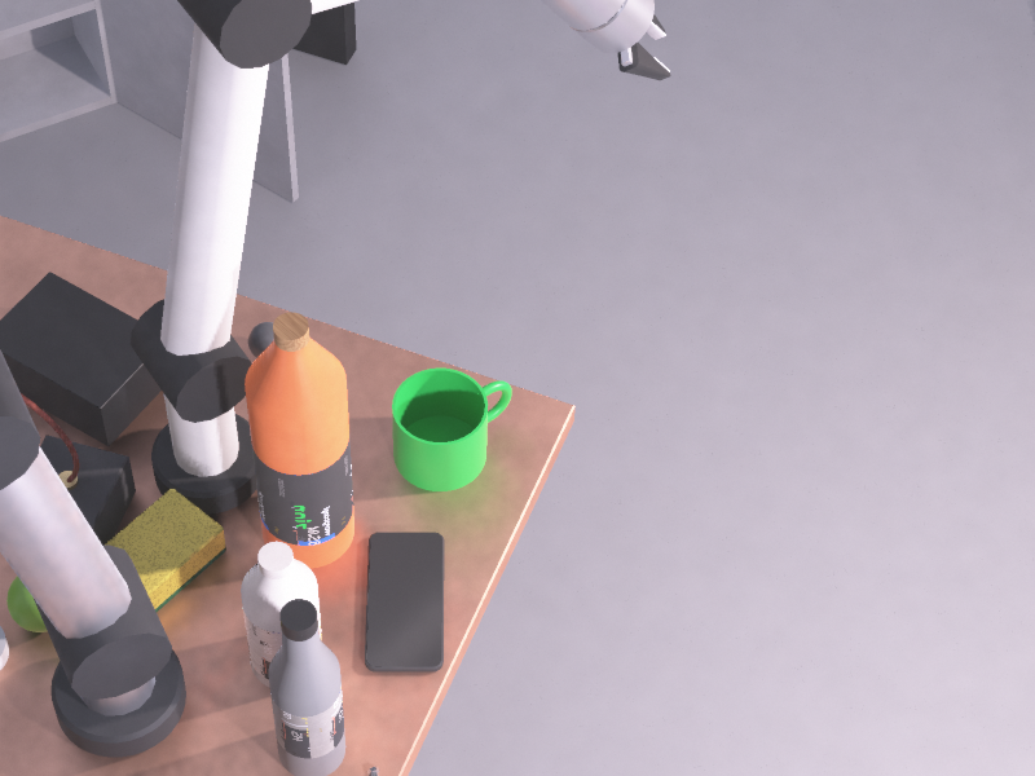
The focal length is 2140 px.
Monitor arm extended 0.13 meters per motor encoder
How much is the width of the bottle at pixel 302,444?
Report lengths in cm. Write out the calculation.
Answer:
Distance ≈ 188.2 cm
Edges: (253, 445), (348, 434)
Span in the image = sqrt((348 - 253)^2 + (445 - 434)^2) = 96 px
True span = distance * span in the image / focal length = 188.2 * 96 / 2140 = 8.4 cm
